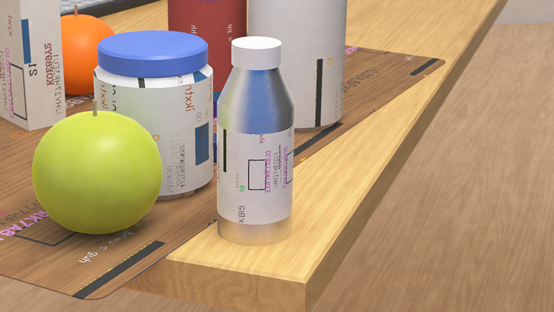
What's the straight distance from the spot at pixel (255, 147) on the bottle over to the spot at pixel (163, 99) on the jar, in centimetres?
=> Estimated: 8.9 centimeters.
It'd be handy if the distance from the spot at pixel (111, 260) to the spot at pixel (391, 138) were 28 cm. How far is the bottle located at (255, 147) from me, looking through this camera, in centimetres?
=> It's 60.9 centimeters away.
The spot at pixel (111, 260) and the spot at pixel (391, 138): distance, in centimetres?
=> Looks like 30.2 centimeters.
